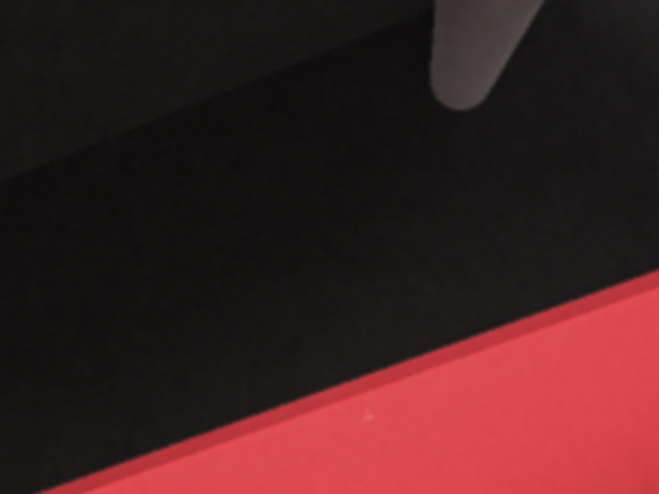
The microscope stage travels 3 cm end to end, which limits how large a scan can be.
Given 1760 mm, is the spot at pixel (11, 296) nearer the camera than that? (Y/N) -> Y
